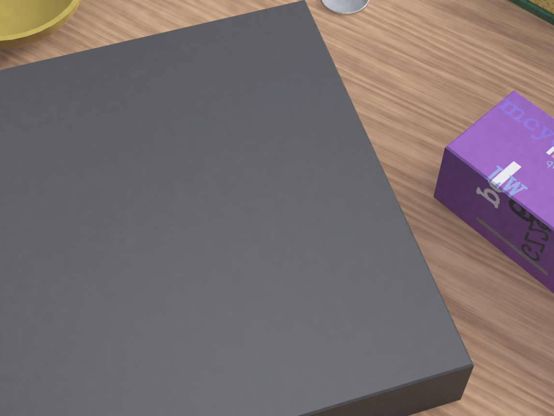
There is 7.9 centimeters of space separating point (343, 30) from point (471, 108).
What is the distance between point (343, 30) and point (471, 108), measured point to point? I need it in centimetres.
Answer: 7.9 centimeters
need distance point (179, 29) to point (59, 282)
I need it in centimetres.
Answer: roughly 14 centimeters
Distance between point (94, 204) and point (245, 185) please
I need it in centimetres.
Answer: roughly 6.3 centimeters
